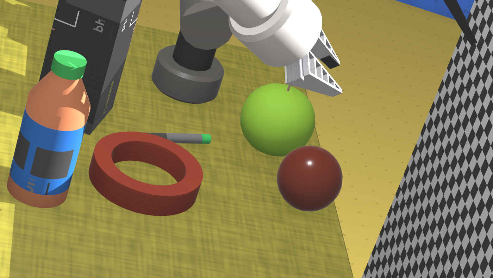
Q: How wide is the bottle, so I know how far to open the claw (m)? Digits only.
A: 0.06
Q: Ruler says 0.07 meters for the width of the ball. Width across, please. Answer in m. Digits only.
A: 0.07
